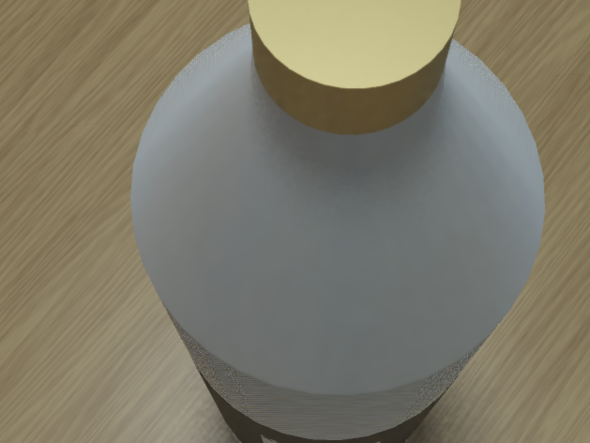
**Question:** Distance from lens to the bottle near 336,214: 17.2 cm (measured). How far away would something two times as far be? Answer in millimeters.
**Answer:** 344 millimeters

